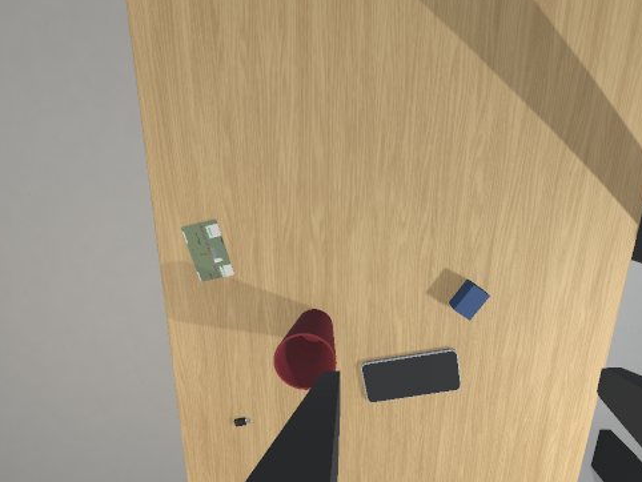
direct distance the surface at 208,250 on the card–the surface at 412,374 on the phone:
368mm
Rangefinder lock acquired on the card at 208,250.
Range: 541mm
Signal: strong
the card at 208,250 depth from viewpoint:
541mm
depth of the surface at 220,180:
520mm
